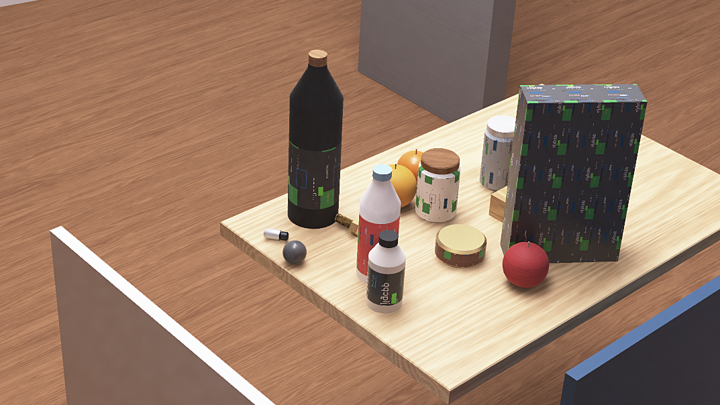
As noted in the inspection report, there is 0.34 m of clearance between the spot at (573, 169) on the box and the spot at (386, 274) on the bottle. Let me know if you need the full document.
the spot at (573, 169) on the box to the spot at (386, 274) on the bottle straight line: 0.34 m.
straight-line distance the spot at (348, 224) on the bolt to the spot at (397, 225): 0.17 m.
